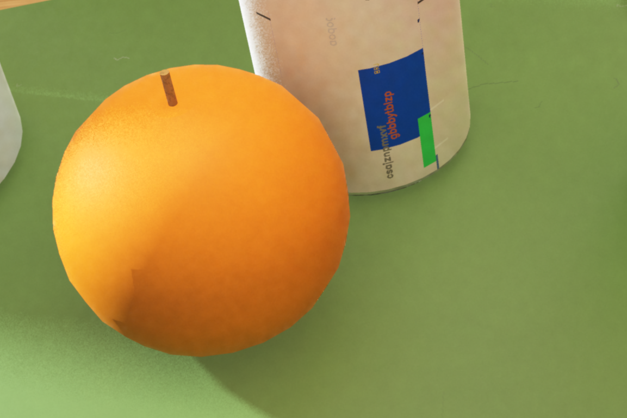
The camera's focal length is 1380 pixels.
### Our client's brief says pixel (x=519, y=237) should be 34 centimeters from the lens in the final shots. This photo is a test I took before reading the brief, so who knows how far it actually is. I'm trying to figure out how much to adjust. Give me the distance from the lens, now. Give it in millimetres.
Around 413 mm.

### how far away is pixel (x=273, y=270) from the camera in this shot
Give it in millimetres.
Around 354 mm.

